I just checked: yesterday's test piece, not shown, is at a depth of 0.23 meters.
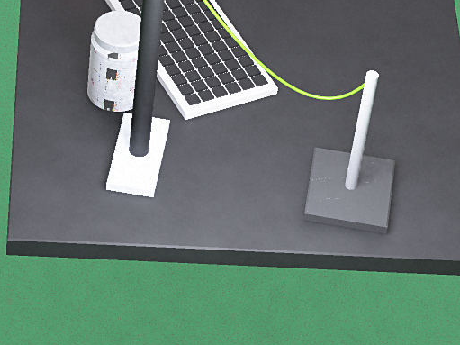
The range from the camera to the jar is 2.69 meters.
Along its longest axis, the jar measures 0.13 meters.
